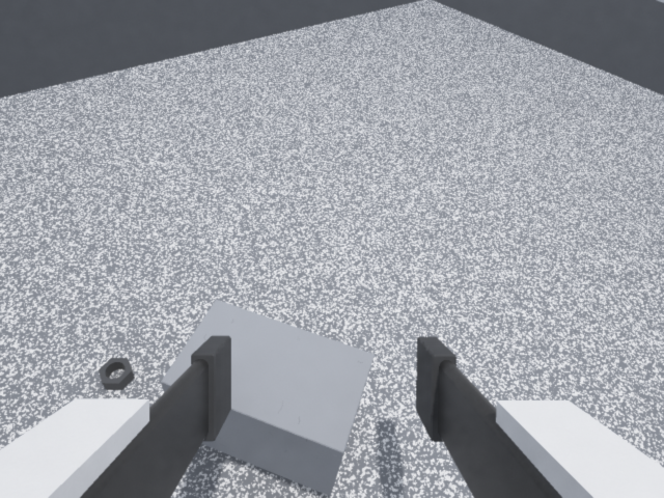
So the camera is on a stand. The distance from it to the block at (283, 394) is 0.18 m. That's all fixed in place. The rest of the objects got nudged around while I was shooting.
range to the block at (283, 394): 0.18 m.
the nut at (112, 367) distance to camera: 0.235 m.
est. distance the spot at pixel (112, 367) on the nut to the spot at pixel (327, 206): 0.184 m.
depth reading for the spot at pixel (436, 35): 0.615 m.
